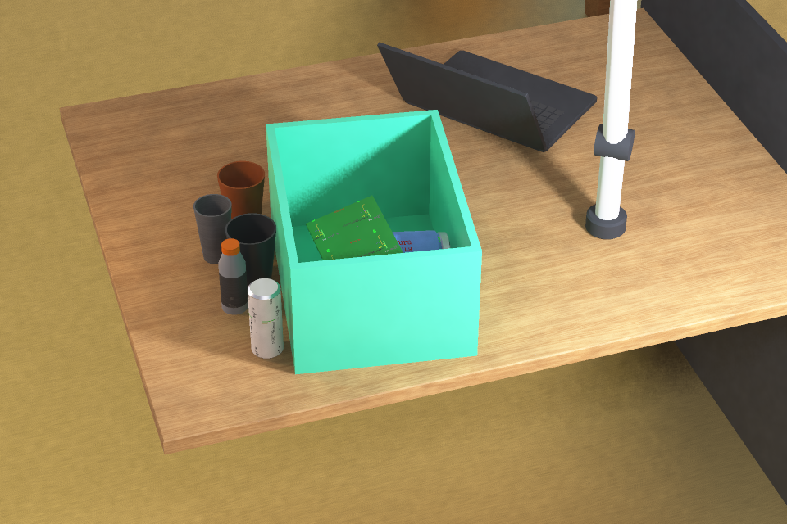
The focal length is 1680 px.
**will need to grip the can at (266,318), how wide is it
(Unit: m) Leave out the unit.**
0.05

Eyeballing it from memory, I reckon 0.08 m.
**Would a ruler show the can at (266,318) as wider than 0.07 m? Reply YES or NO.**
NO

